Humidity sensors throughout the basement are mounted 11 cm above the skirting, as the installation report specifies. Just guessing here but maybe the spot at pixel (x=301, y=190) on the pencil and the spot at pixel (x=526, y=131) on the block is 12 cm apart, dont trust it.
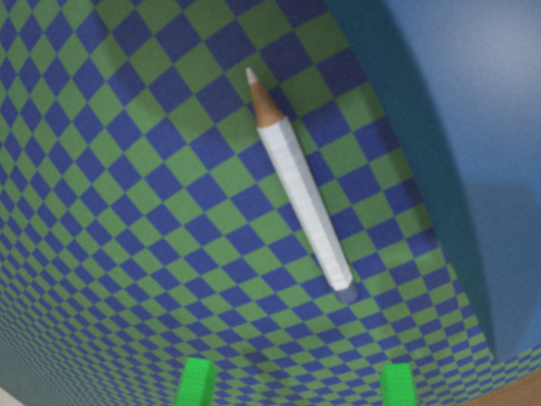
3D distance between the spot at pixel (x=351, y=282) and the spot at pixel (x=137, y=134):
10 cm
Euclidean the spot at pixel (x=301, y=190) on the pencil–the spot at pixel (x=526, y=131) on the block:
7 cm
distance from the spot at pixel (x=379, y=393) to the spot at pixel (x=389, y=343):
7 cm
